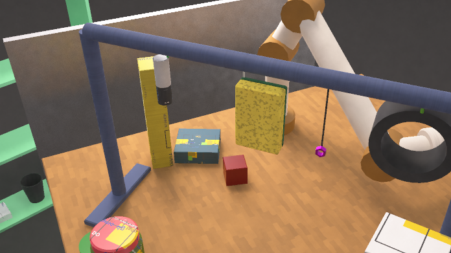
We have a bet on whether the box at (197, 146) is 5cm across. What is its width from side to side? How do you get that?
Depth ≈ 95.0 cm
Endpoints: (175, 146), (219, 146)
Apparent size = 219 − 175 = 44 px
Focal length ≈ 500 px
Physical size = depth × apparent size / focal length = 95.0 × 44 / 500 = 8.4 cm
